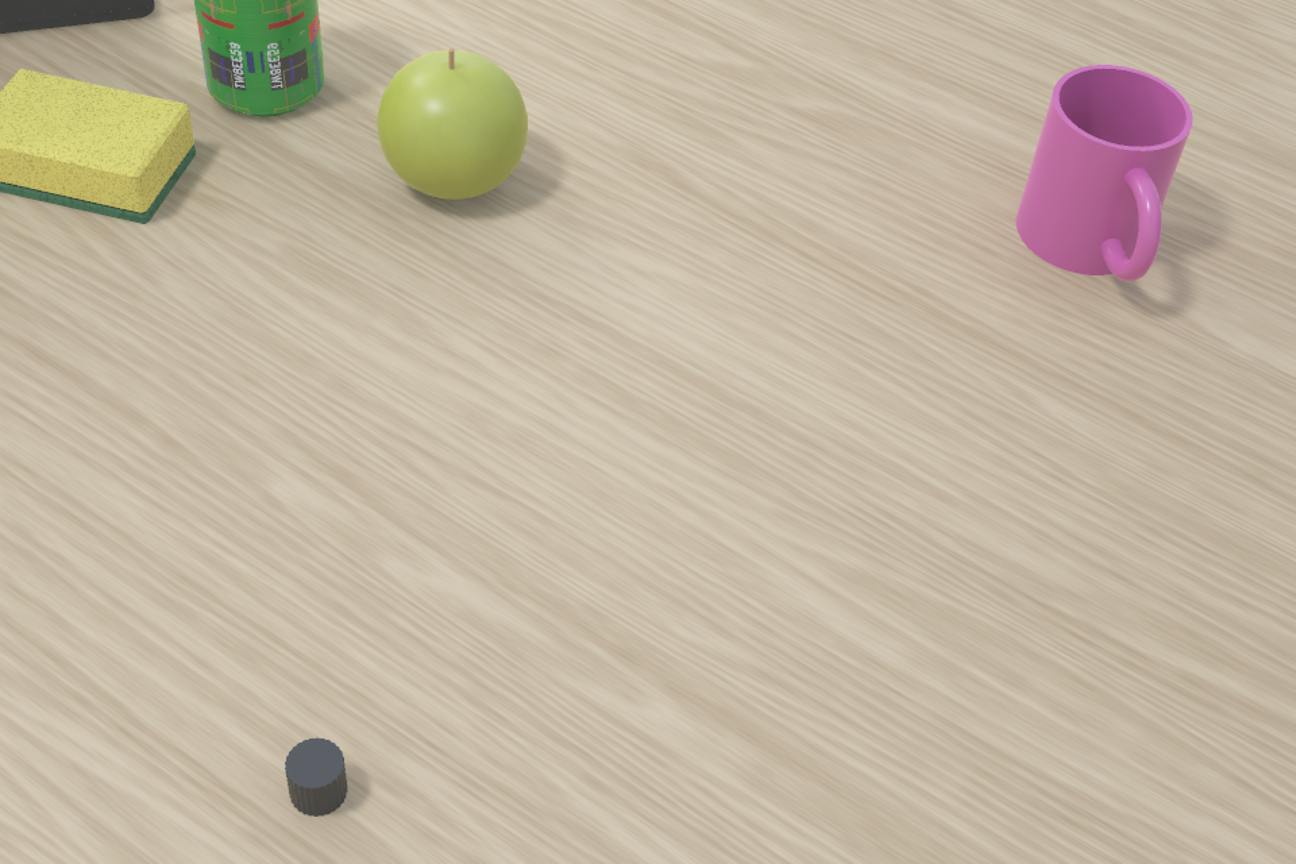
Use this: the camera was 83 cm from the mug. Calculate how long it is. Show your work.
Depth = 83.0 cm (given)
Edges: (1076, 271), (1131, 70)
Size in pixels = sqrt((1131 - 1076)^2 + (271 - 70)^2) = 208 px
Focal length: about 1720 px
True size = depth * size in pixels / focal length = 83.0 * 208 / 1720 = 10.0 cm
